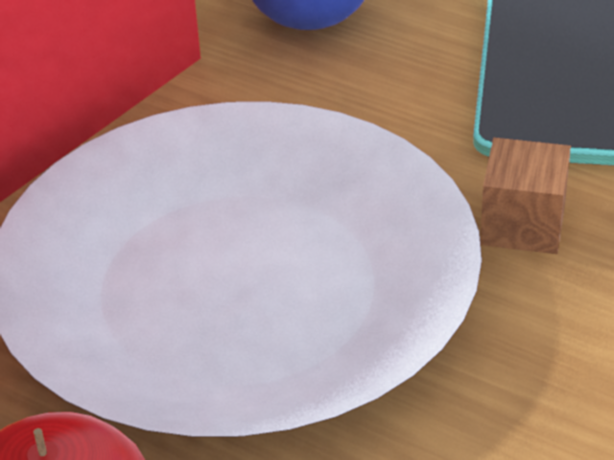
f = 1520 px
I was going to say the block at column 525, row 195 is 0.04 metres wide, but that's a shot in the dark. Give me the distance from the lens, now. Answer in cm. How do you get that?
True size ≈ 3.2 cm
Endpoints: (483, 191), (564, 200)
Size in pixels = √((564 − 483)² + (200 − 191)²) = 81 px
Depth = focal length × true size / size in pixels = 1520 × 3.2 / 81 = 60.0 cm
